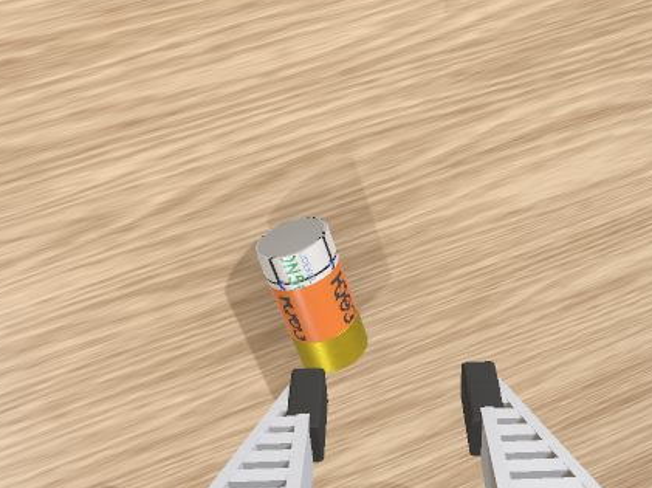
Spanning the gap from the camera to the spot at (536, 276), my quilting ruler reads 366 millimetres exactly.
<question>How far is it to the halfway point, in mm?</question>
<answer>183 millimetres</answer>
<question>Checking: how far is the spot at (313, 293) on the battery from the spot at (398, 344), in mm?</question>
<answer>around 84 millimetres</answer>
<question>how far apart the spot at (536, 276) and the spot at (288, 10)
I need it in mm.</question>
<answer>around 194 millimetres</answer>
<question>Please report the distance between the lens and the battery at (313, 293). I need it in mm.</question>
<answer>around 296 millimetres</answer>
